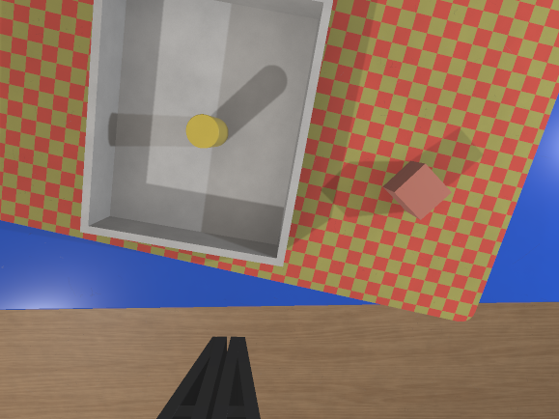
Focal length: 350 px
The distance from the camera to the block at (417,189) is 12.7 inches.
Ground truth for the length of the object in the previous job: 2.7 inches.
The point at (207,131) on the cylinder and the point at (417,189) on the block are 7.8 inches apart.
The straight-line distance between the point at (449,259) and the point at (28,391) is 58.7 inches.
